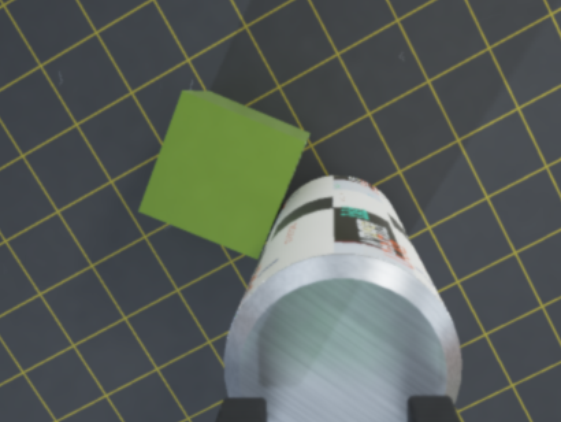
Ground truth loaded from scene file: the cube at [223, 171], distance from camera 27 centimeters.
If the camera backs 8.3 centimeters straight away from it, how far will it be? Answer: 35.3 centimeters
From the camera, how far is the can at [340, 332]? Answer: about 16.2 centimeters
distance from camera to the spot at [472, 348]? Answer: about 33.6 centimeters
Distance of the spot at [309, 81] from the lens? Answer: about 31.6 centimeters
